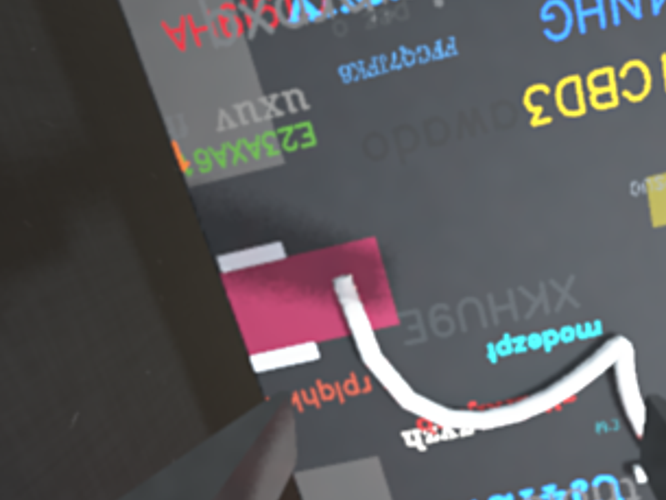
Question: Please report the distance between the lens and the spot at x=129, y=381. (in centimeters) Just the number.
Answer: 30.4

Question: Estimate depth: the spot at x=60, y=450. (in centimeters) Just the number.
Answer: 25.5

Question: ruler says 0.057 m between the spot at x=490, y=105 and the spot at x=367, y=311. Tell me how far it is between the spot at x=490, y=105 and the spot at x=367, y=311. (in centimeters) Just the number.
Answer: 5.7

